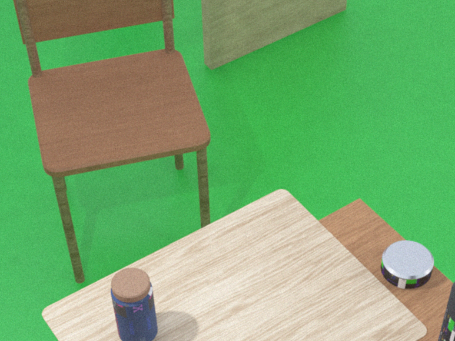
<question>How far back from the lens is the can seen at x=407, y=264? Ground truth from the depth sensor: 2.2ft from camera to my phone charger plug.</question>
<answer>5.1ft.</answer>
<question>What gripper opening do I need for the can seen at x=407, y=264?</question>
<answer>0.3ft.</answer>
